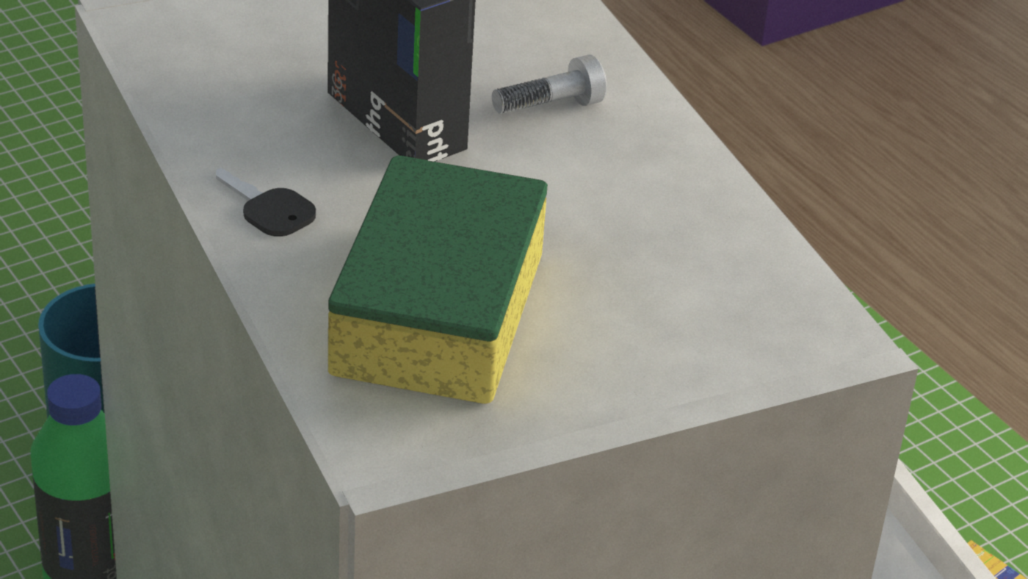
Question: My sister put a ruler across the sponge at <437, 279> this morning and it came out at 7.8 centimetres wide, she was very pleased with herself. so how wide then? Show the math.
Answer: Actual size = 7.8 cm (from the question)
No estimate is needed, so the answer is 7.8 cm.
